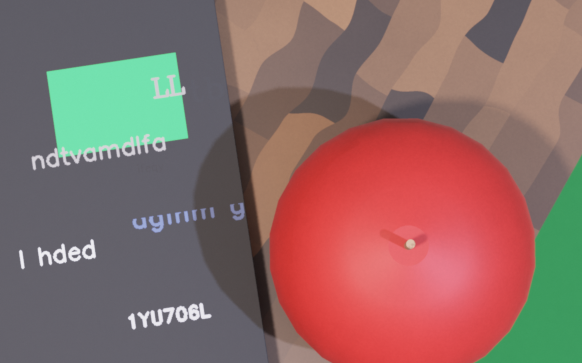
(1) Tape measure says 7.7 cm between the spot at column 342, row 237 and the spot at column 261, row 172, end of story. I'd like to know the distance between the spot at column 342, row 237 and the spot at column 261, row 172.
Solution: 7.7 cm
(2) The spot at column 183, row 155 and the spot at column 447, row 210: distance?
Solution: About 10 cm
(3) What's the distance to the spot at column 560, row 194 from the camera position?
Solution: About 149.5 cm
